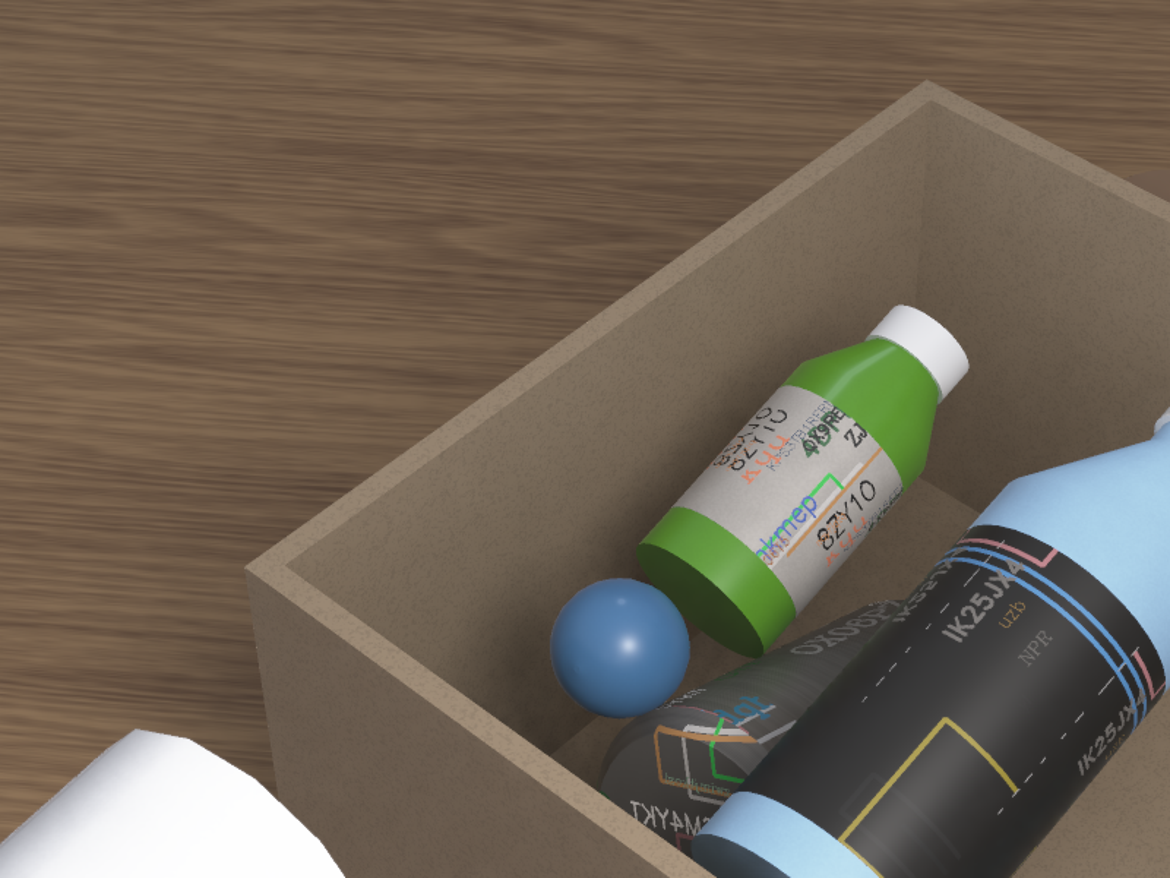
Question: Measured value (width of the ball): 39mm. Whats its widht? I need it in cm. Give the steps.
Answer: True size = 3.9 cm (as stated)
Answer: 3.9 cm
